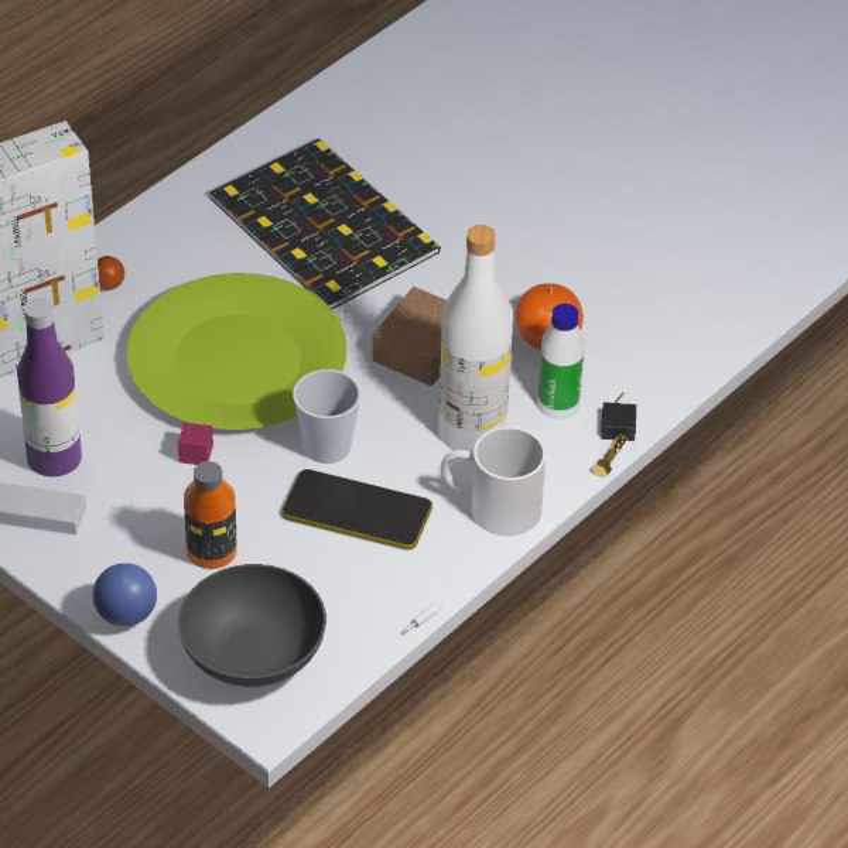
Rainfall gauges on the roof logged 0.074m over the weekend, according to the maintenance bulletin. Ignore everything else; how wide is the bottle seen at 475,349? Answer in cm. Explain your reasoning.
Depth ≈ 320.1 cm
Opposite edges: (441, 336), (510, 340)
Size in pixels = √((510 − 441)² + (340 − 336)²) = 69 px
Focal length ≈ 2980 px
Physical size = depth × size in pixels / focal length = 320.1 × 69 / 2980 = 7.4 cm
